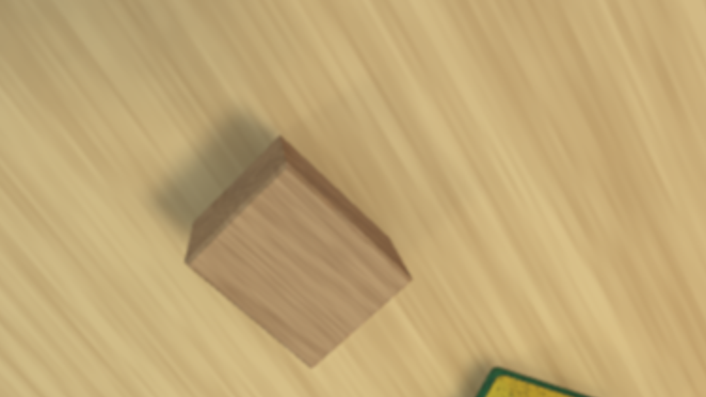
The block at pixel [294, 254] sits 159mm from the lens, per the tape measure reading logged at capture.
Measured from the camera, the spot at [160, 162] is 176mm away.
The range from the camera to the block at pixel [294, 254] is 159mm.
